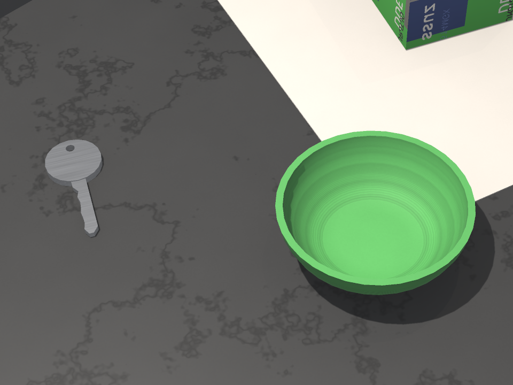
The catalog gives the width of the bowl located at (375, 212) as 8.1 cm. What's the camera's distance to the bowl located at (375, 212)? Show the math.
Actual size = 8.1 cm, as given
Endpoints: (277, 220), (474, 204)
Size in pixels = √((474 - 277)² + (220 - 204)²) = 198 px
Focal length ≈ 1100 px
Depth = focal length · actual size / size in pixels = 1100 · 8.1 / 198 = 45.0 cm
